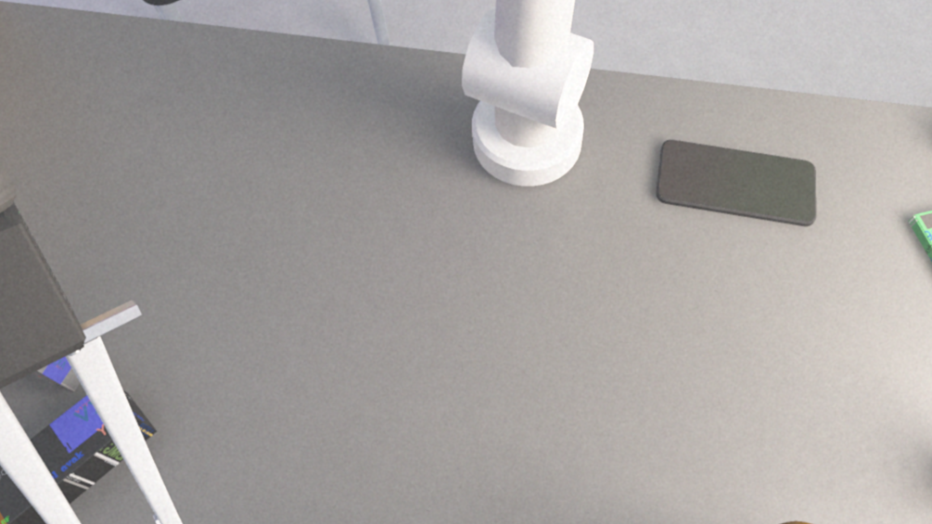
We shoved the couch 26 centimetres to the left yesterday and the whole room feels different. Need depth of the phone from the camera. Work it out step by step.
Physical size ~ 14.3 cm
Opposite edges: (658, 170), (815, 194)
Size in the image = sqrt((815 - 658)**2 + (194 - 170)**2) = 159 px
Focal length ~ 760 px
Depth = focal length * physical size / size in the image = 760 * 14.3 / 159 = 68.4 cm
